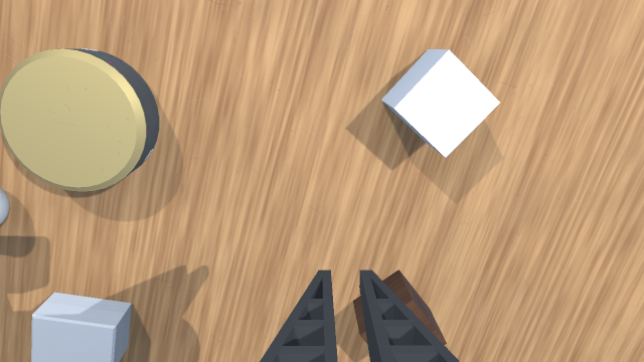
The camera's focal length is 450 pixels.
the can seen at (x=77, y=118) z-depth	26 centimeters
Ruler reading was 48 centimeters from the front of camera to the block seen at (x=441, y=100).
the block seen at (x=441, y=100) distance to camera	48 centimeters
